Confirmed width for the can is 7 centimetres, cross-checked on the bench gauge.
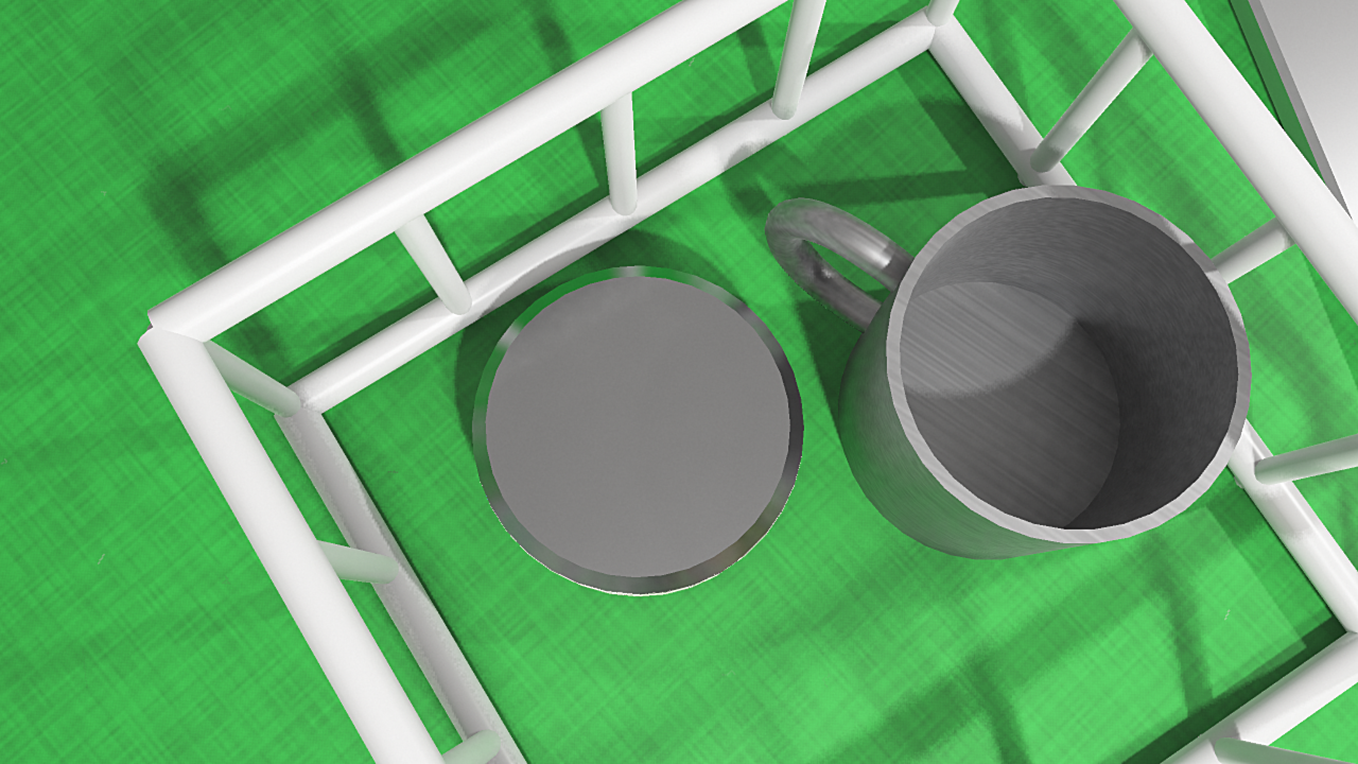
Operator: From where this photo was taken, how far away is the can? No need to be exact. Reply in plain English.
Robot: The depth is 26 centimetres.
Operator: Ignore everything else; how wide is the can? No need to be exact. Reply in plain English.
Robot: 7 centimetres
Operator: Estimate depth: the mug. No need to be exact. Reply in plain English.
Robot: The depth is 29 centimetres.
